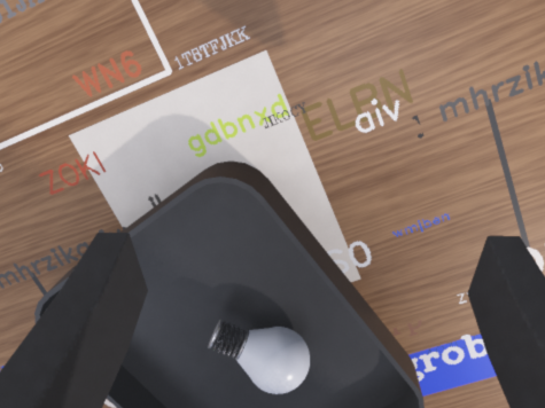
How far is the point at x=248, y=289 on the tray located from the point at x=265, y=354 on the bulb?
3 cm.
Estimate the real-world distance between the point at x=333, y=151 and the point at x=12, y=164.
14 cm.
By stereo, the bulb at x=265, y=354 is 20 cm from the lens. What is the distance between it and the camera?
20 cm.
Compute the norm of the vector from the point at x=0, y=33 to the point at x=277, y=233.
13 cm.
